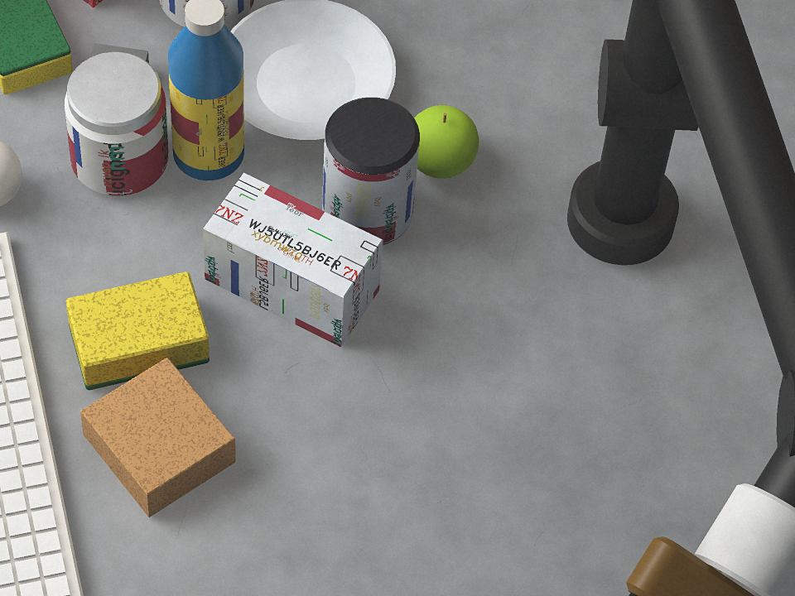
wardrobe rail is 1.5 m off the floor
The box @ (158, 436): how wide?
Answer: 0.09 m
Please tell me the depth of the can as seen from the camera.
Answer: 1.88 m
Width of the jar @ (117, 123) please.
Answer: 0.08 m
